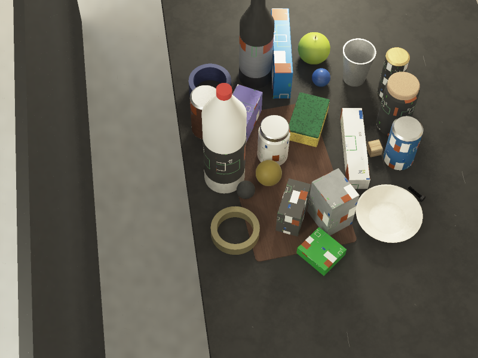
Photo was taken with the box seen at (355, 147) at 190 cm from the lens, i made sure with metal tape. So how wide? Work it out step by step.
Distance from the camera ~ 190.0 cm (from the question)
Endpoints: (343, 149), (366, 147)
Span in the image = sqrt((366 - 343)**2 + (149 - 147)**2) = 23 px
Focal length ~ 860 px
Physical span = distance from the camera * span in the image / focal length = 190.0 * 23 / 860 = 5.1 cm
